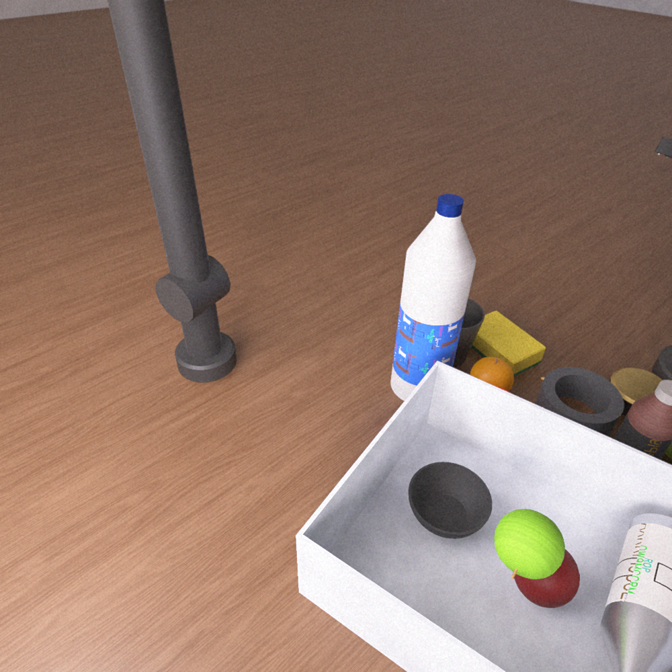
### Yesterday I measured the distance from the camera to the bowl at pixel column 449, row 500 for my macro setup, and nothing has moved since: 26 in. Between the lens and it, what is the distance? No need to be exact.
26 in

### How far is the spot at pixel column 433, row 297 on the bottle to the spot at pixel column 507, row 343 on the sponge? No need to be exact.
Roughly 10 in

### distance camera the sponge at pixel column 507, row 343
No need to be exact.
Roughly 33 in

